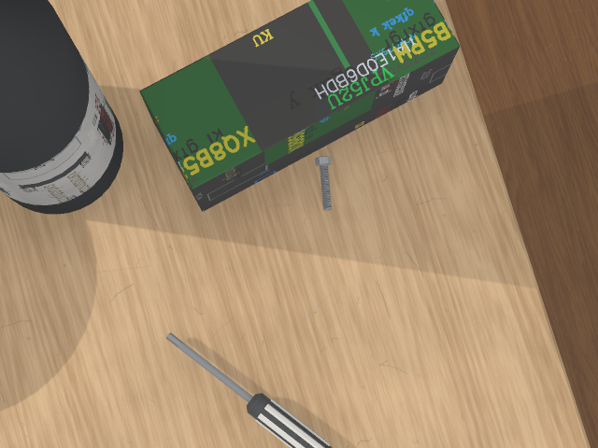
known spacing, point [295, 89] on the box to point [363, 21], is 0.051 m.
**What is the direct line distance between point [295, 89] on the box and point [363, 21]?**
0.051 m

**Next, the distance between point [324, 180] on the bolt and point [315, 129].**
around 0.065 m

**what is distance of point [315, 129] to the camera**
around 0.72 m

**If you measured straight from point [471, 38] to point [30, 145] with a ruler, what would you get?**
around 0.973 m

